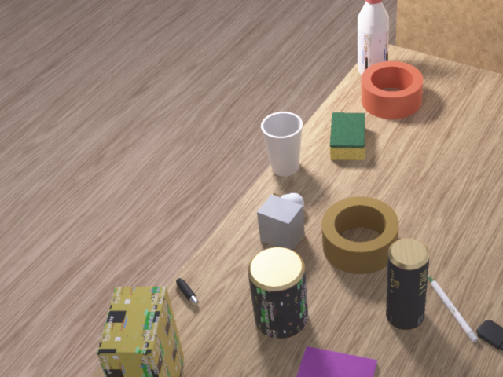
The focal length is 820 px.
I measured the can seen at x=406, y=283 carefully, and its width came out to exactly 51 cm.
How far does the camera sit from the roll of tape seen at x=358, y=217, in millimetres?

Roughly 1253 mm.

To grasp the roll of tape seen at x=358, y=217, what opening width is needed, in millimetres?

roughly 109 mm

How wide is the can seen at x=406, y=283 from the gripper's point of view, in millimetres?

51 cm can't be right. It looks like about 51 mm.

